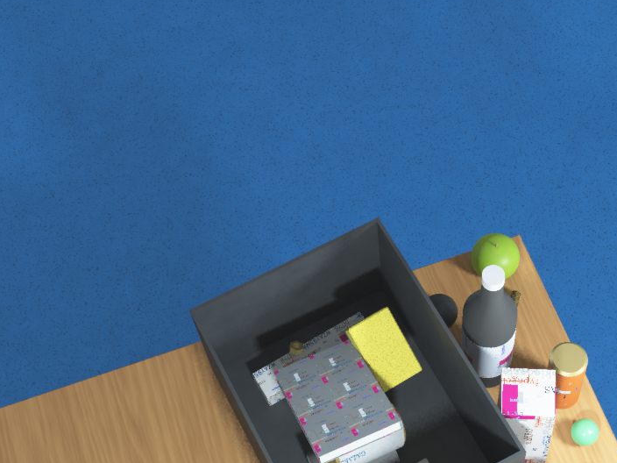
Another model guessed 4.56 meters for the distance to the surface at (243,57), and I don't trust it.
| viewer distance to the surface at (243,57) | 3.38 meters |
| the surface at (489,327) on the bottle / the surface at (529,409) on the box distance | 0.13 meters |
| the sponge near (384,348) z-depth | 1.83 meters |
